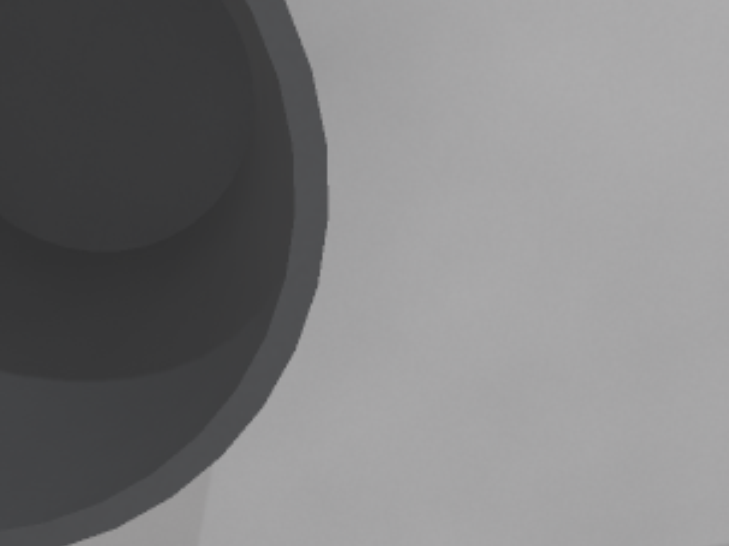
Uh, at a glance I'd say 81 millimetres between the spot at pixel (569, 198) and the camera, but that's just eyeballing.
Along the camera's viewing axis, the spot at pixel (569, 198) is 188 millimetres out.
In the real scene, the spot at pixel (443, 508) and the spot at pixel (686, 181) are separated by 65 millimetres, point to point.
